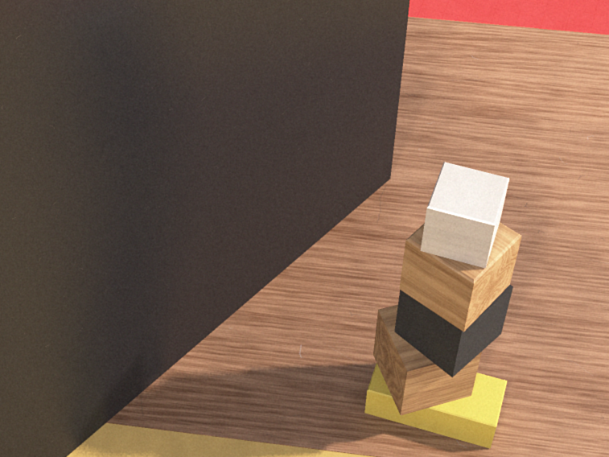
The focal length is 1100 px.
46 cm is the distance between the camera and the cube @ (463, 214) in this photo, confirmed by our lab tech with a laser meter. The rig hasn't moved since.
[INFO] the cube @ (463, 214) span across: 3 cm
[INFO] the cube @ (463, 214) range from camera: 46 cm
